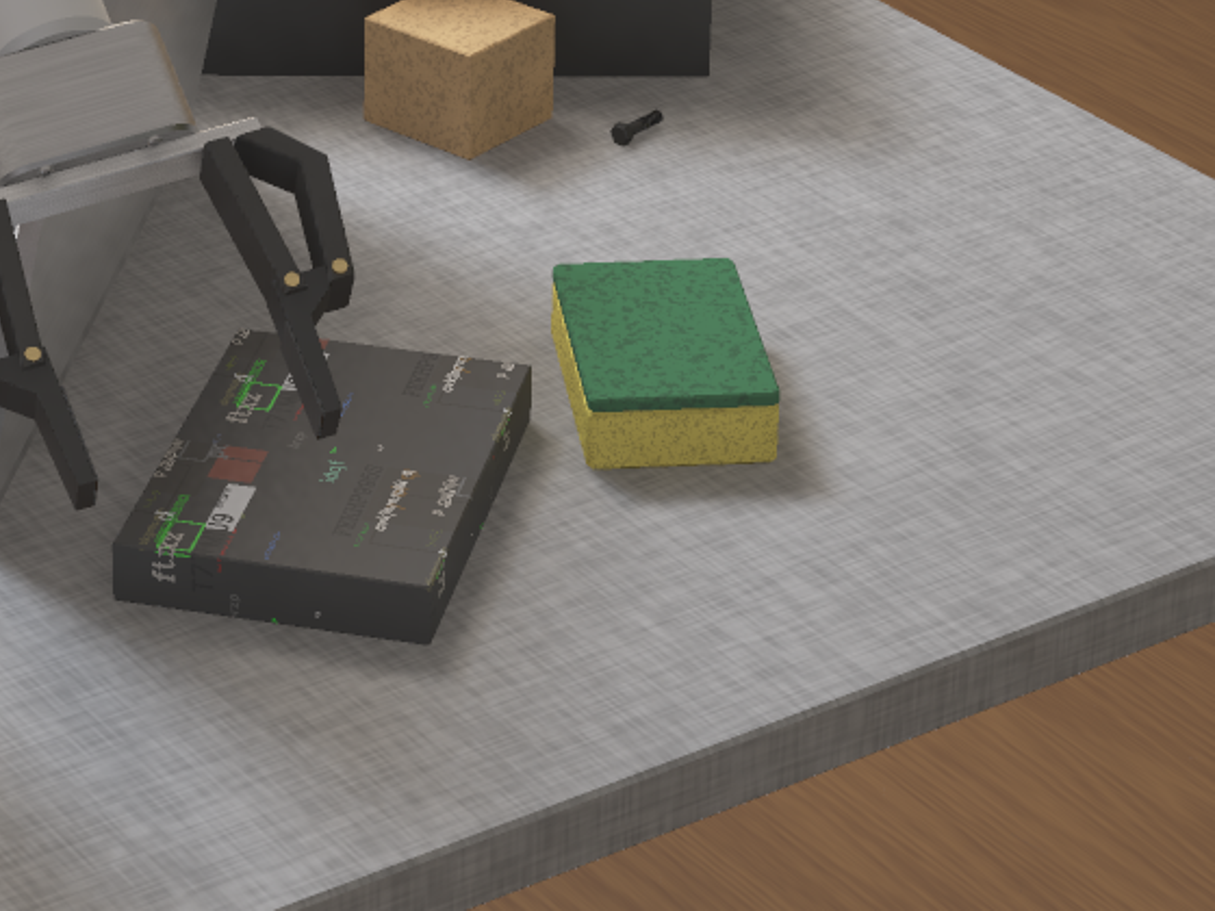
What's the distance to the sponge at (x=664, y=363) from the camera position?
about 1.69 m

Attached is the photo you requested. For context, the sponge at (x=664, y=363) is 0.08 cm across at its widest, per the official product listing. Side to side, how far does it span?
That 0.08 cm doesn't fit this picture. I'd estimate 0.08 m.

